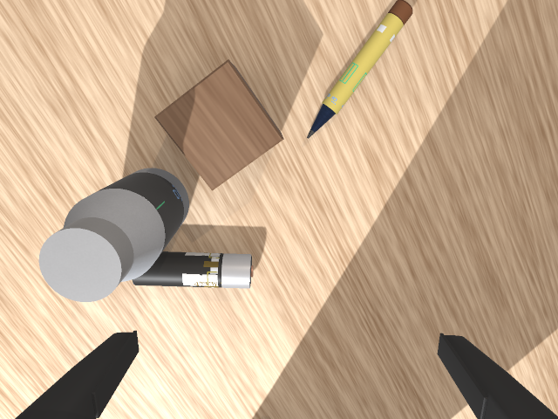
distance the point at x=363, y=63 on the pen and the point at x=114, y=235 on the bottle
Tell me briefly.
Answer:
14.9 centimetres
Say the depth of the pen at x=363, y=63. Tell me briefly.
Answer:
Its depth is about 19.5 centimetres.
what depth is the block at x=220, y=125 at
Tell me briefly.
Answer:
About 17.1 centimetres.
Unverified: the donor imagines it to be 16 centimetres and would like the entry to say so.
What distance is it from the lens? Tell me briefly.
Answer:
It's about 17.1 centimetres away.
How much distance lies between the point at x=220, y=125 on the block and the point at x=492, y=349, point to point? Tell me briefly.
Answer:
24.4 centimetres
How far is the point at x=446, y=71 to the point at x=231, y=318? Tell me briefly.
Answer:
approx 20.2 centimetres
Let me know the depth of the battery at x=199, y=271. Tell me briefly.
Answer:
21.6 centimetres or so.
